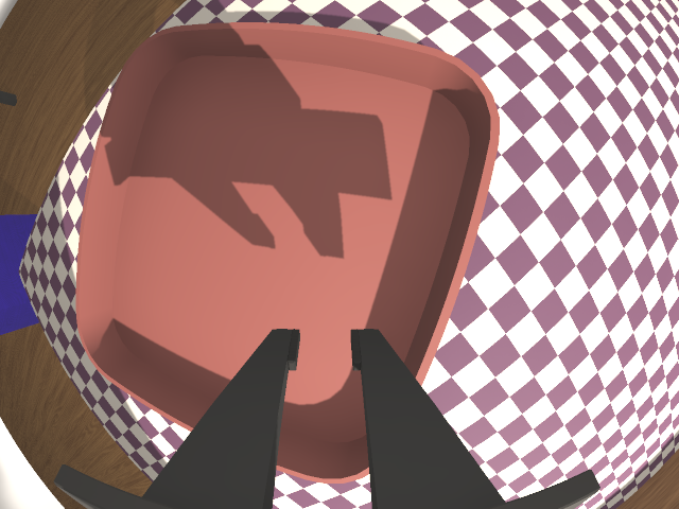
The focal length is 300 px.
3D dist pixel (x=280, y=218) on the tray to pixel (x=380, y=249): 0.044 m
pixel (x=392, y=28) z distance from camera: 0.115 m
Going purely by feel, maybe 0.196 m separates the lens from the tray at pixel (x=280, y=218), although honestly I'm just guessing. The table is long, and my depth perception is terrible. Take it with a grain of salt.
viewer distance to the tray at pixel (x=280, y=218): 0.127 m
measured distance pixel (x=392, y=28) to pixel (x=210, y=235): 0.131 m
